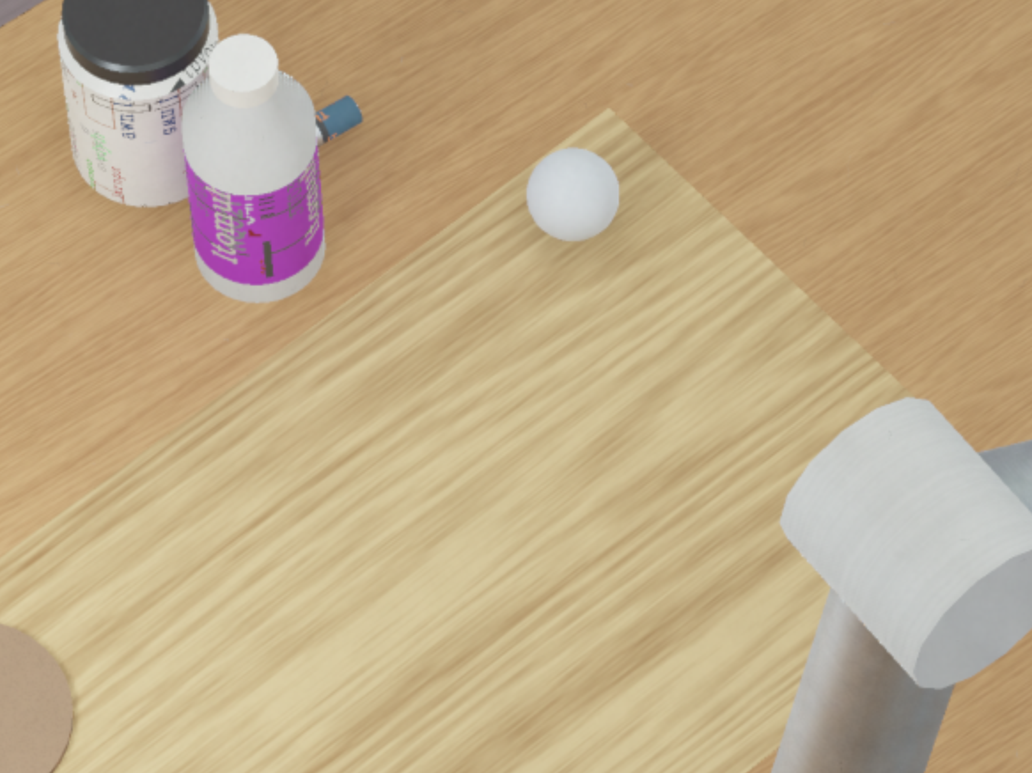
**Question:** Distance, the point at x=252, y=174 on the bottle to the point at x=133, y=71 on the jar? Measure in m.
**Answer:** 0.07

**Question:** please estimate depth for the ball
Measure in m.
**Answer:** 3.39

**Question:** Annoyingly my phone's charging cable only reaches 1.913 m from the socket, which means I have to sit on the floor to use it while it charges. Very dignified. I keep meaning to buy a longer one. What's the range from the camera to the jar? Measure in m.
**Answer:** 3.34

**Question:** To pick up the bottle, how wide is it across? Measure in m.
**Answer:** 0.06

